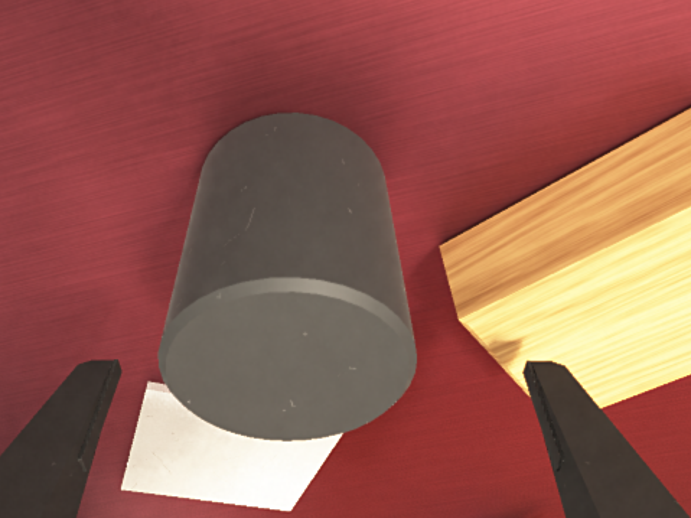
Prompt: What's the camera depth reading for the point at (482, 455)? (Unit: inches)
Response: 8.9

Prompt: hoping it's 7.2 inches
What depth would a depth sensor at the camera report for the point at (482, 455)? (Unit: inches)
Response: 8.9

